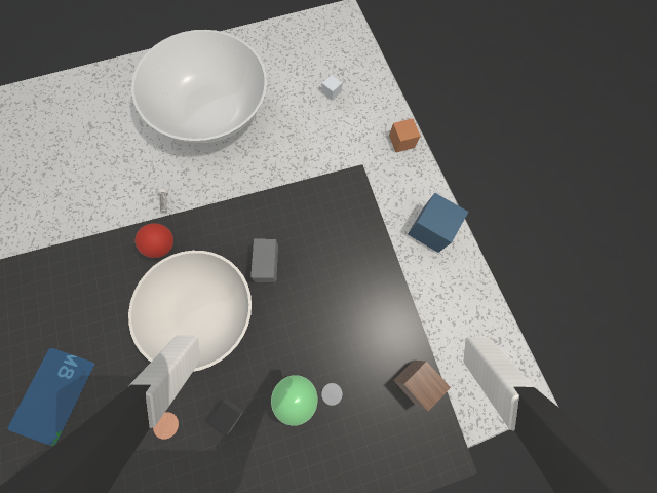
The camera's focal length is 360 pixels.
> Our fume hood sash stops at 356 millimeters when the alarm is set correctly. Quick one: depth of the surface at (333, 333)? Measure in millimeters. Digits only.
410
